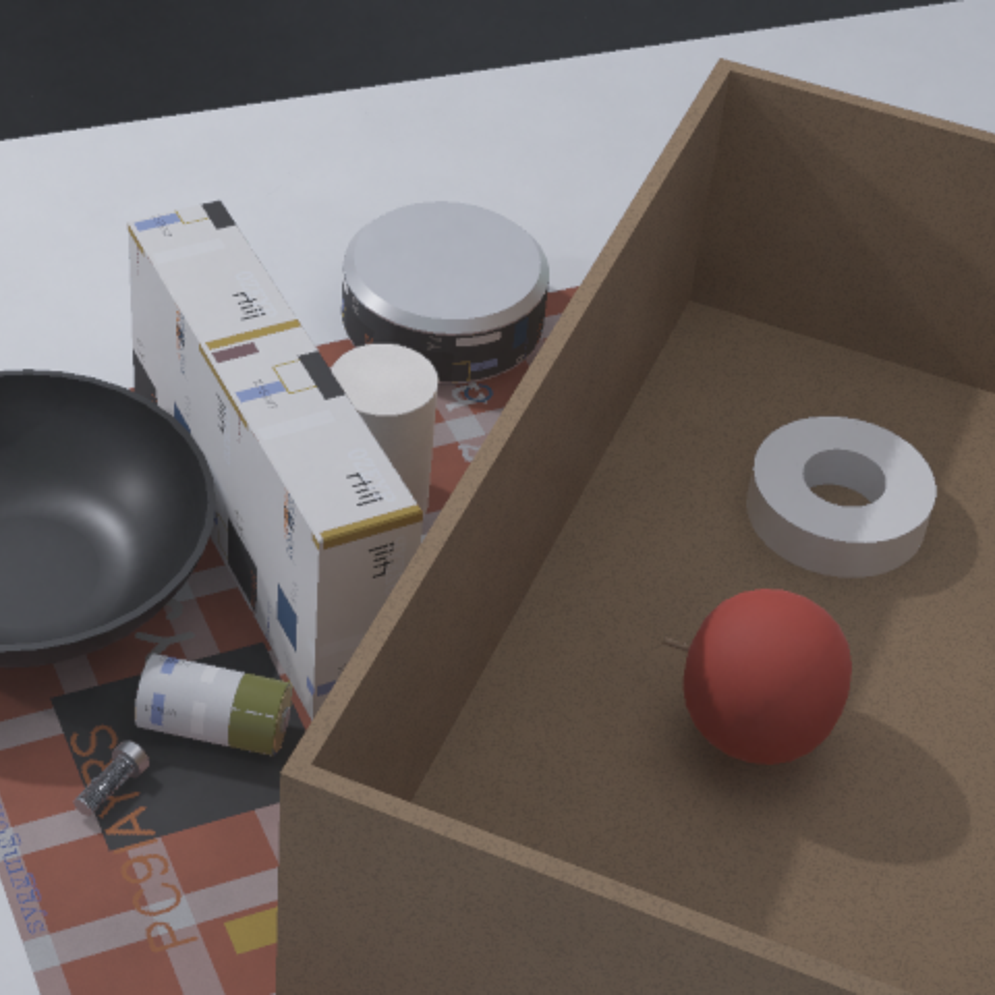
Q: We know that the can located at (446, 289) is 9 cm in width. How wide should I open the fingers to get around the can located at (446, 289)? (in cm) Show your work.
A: Real span = 9.0 cm (as stated)
No estimate is needed, so the answer is 9.0 cm.
